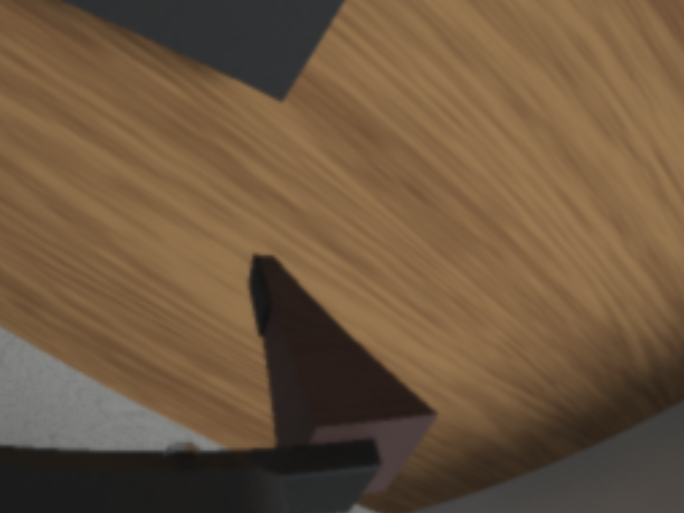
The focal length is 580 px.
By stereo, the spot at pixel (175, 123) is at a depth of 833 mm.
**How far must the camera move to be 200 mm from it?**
633 mm

